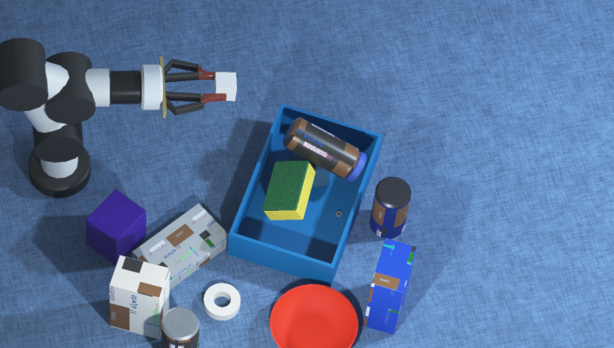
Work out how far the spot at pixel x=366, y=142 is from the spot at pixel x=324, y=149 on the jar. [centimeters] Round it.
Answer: 14
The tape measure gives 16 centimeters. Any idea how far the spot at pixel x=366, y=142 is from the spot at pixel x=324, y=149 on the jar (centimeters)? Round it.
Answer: 16
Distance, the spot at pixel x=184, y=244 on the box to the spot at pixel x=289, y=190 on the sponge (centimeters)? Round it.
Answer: 24
